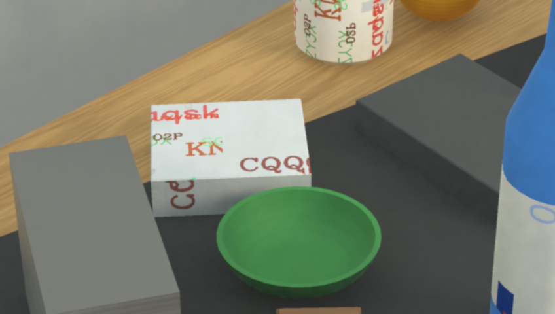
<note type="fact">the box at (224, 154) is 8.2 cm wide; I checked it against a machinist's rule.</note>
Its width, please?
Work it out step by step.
Real span = 8.2 cm (from the question)
So the width is 8.2 cm.
